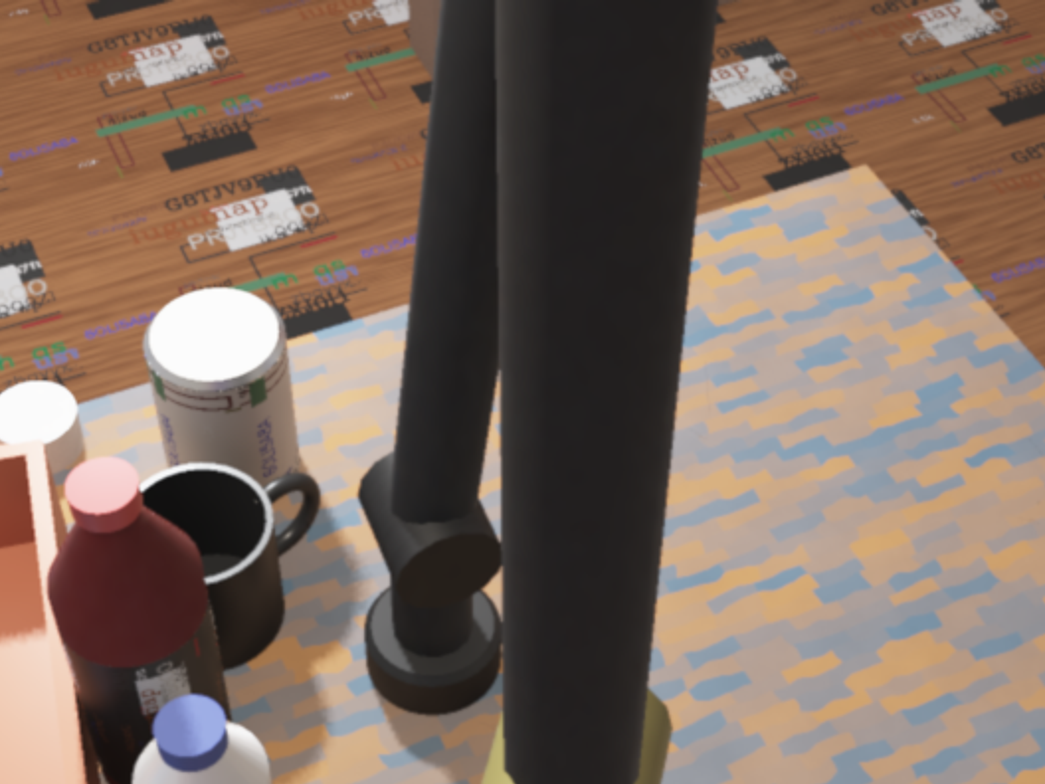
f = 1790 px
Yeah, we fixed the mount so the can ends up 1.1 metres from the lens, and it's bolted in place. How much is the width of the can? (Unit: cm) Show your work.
Depth ≈ 110.0 cm (given)
Edges: (154, 397), (289, 381)
Span in pixels = √((289 − 154)² + (397 − 381)²) = 136 px
True span = depth × span in pixels ÷ focal length = 110.0 × 136 ÷ 1790 = 8.4 cm
